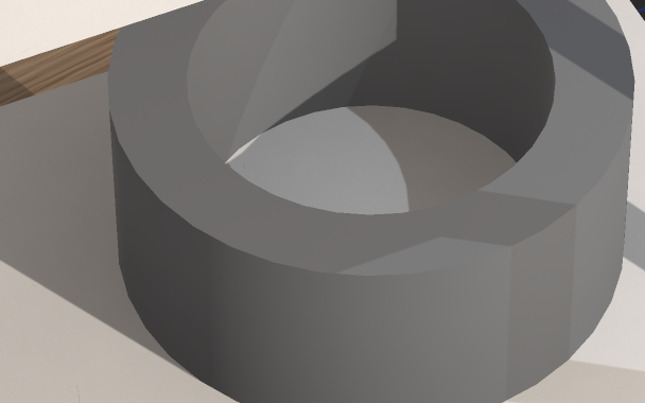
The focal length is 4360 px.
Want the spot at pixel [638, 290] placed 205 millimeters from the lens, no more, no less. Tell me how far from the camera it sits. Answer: 923 millimeters
